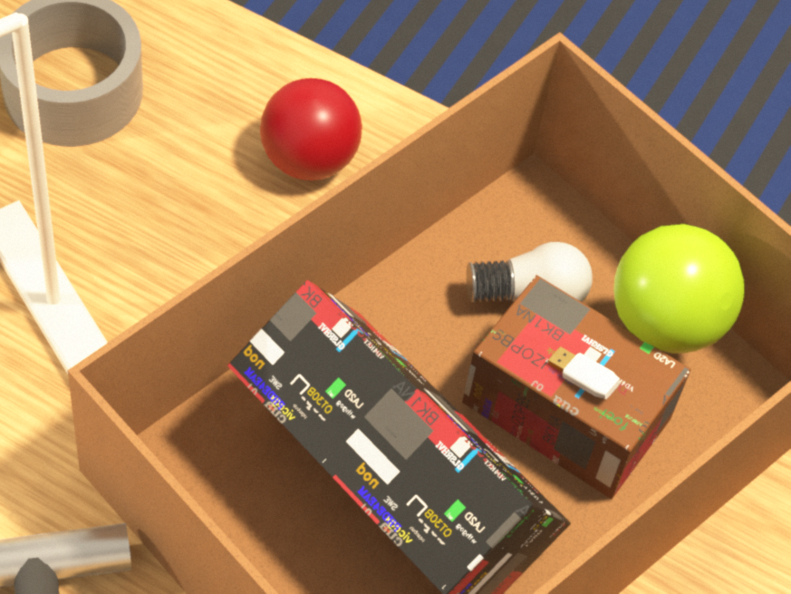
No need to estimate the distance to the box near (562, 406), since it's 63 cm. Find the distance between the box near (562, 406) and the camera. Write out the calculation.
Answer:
Depth: about 63.0 cm (as stated)
Answer: 63.0 cm
